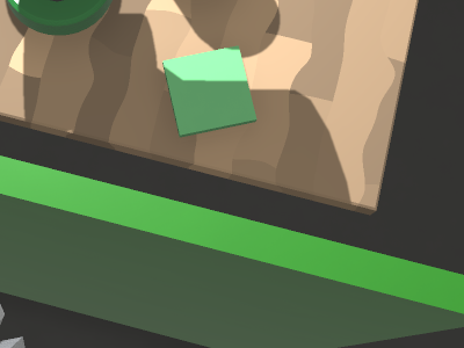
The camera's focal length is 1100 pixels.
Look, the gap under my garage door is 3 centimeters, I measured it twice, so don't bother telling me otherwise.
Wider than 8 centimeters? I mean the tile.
No
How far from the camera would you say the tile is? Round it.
95 centimeters
